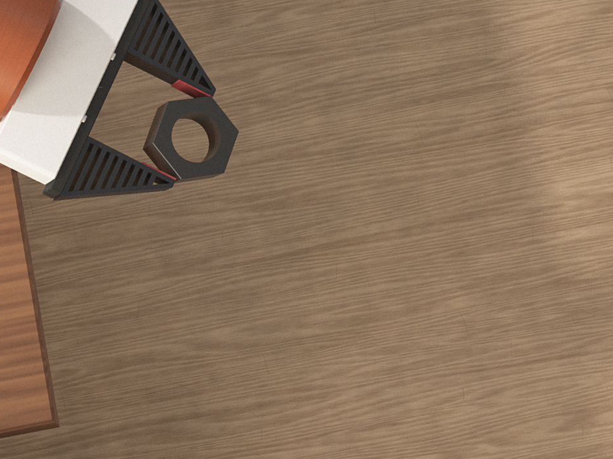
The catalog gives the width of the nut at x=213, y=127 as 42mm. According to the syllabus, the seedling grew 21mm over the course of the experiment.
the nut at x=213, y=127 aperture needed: 42mm
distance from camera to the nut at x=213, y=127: 755mm
